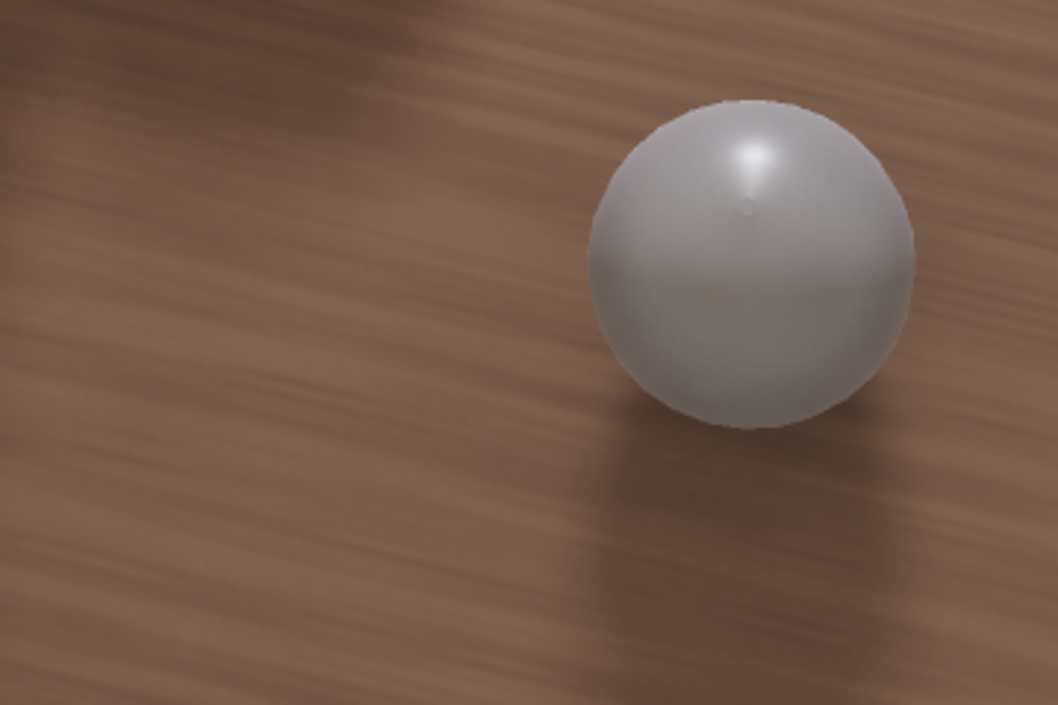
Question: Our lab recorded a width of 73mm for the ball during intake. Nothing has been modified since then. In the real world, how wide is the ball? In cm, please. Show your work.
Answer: Real span = 7.3 cm (given)
Answer: 7.3 cm
